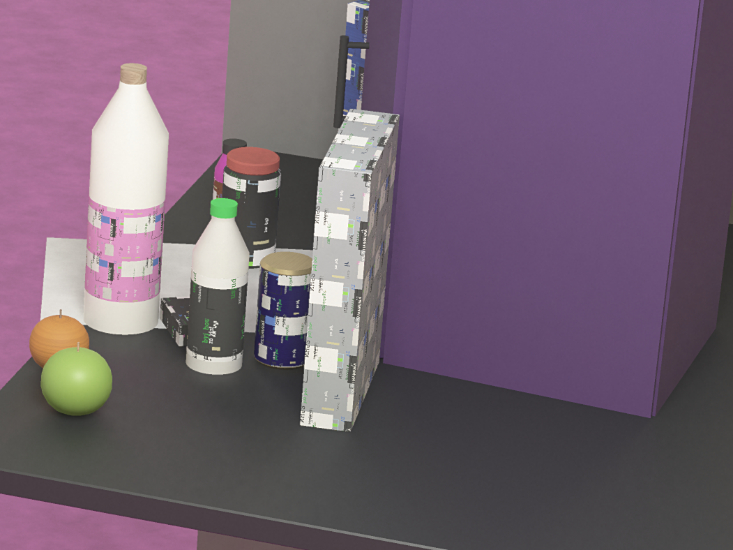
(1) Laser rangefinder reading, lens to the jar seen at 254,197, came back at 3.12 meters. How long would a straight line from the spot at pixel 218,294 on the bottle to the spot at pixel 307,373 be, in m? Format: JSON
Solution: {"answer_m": 0.13}
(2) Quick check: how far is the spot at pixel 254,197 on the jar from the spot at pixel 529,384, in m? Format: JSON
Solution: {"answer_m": 0.36}
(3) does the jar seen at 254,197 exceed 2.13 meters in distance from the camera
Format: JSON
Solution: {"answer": true}
